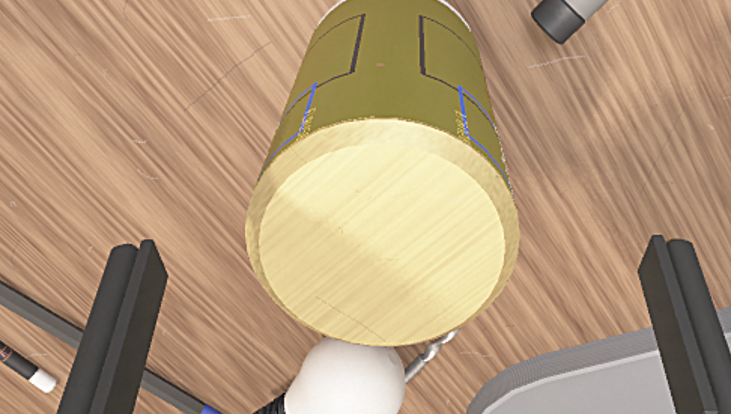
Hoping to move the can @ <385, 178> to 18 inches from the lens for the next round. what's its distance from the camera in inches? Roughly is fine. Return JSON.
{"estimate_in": 6}
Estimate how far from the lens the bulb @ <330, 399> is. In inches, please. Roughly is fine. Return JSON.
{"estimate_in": 12}
